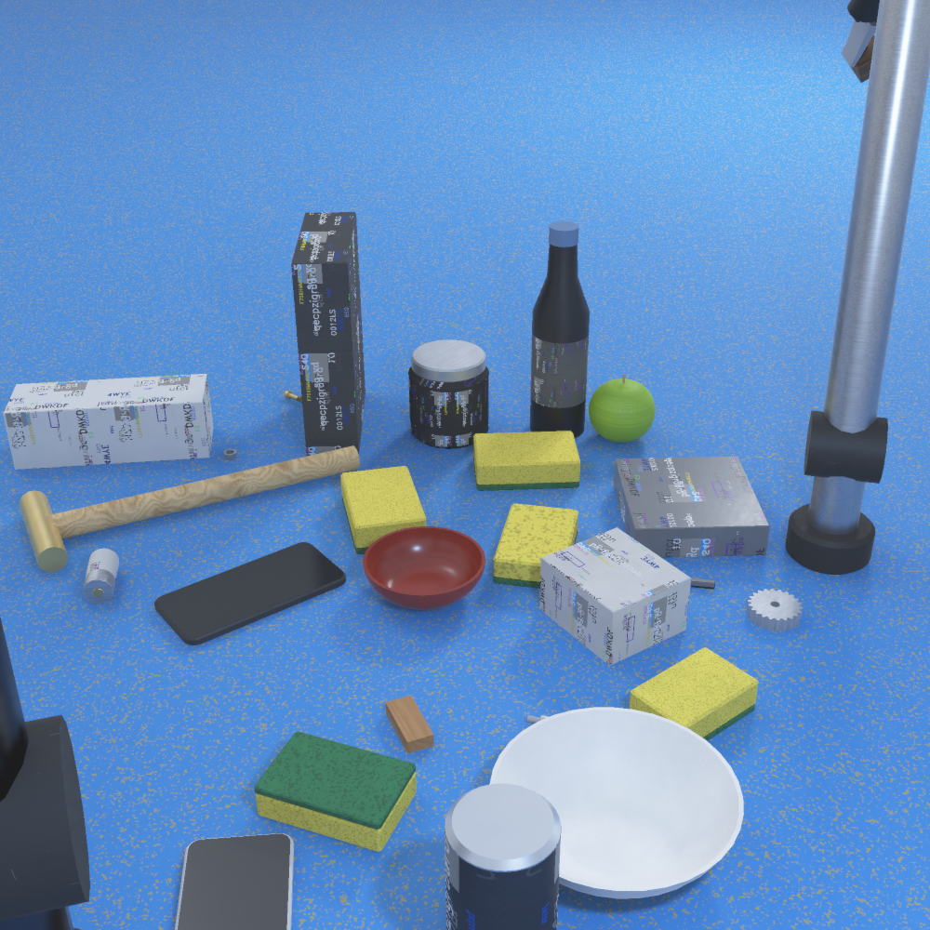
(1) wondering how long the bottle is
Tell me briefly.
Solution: Somewhere around 0.224 m.
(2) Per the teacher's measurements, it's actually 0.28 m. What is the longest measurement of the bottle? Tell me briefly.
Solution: I'll go with the given 0.28 m.
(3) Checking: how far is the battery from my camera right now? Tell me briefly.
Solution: 1.353 m from the camera.
